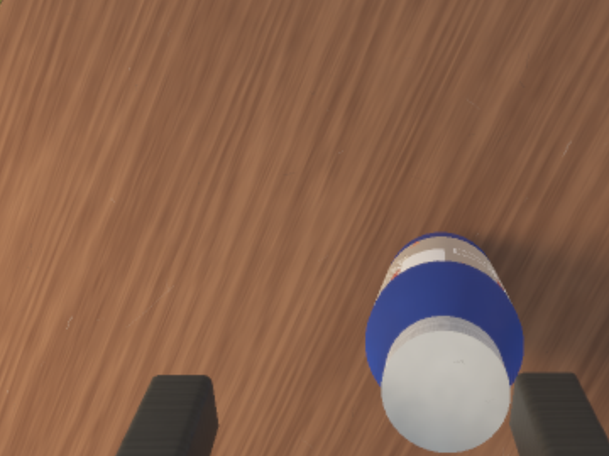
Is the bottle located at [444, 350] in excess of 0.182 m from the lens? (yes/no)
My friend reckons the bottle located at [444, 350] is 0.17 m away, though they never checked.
No
